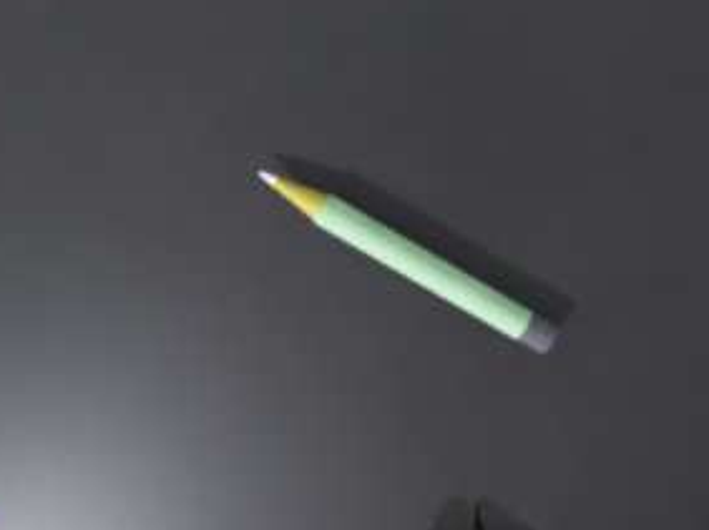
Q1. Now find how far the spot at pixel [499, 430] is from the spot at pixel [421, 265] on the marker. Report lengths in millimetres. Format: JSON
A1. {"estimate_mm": 75}

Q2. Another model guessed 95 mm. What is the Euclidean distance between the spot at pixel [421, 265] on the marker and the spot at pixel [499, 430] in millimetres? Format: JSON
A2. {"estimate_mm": 75}

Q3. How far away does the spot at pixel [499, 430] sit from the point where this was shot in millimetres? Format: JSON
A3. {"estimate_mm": 318}

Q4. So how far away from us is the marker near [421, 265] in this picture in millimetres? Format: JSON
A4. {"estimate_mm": 293}

